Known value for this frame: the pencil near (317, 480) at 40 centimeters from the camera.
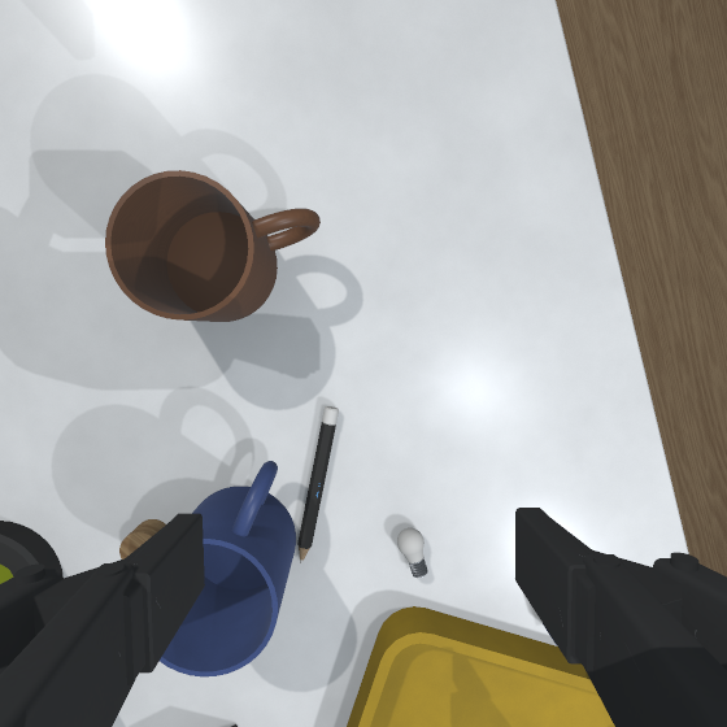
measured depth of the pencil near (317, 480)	40 centimeters
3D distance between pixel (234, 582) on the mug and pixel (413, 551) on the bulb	17 centimeters
